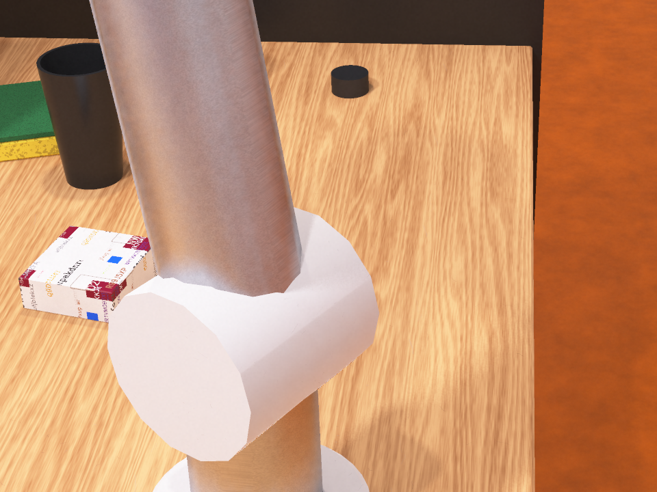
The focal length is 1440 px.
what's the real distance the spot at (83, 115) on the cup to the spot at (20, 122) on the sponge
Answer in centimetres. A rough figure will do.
~13 centimeters.
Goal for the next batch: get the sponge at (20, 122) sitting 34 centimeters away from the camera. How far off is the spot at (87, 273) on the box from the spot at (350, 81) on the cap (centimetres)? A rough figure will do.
~40 centimeters.
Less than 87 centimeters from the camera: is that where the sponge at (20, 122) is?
No.
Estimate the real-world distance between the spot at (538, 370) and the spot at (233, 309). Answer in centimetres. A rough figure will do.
~165 centimeters.
